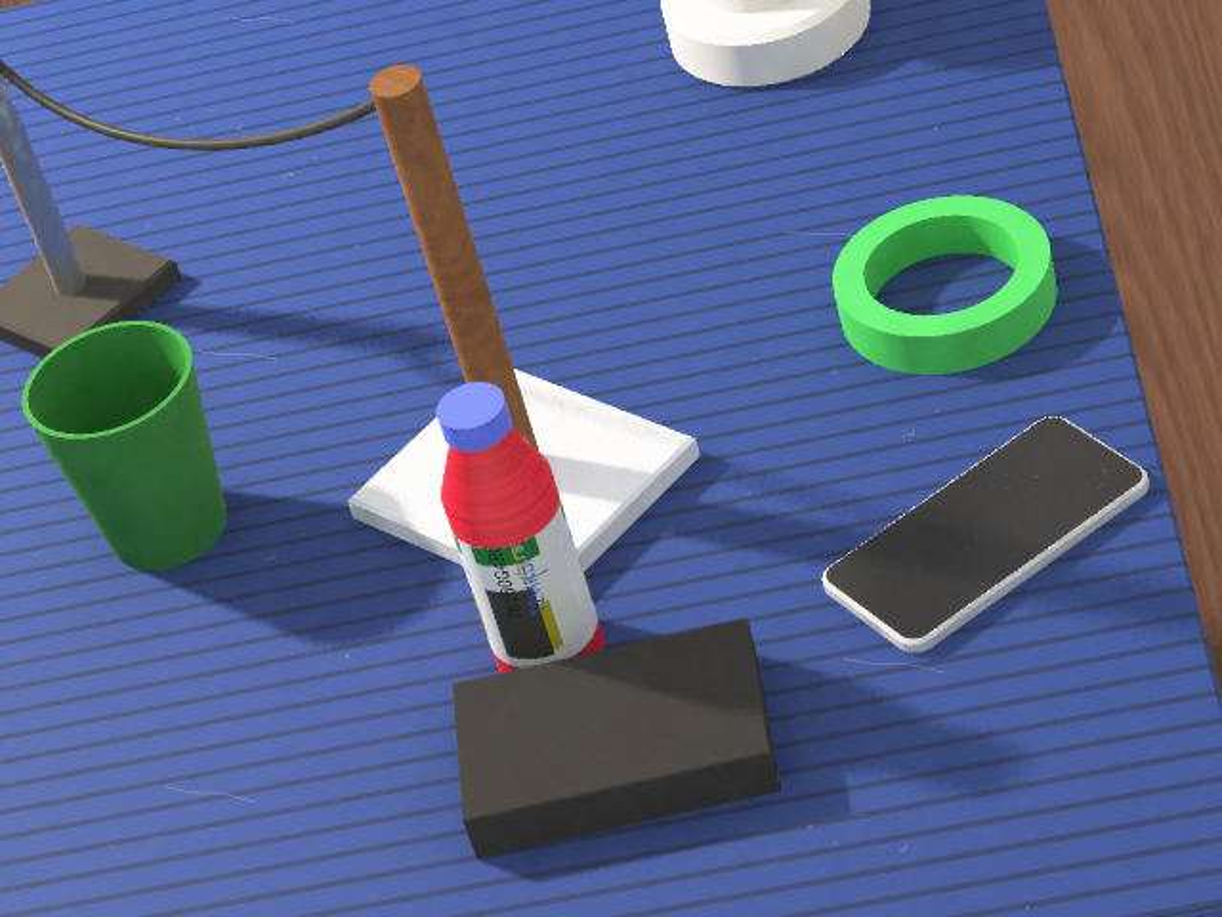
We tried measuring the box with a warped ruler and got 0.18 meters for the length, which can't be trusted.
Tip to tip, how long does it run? Estimated 0.13 meters.
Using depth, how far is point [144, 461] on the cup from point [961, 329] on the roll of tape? Close to 0.39 meters.
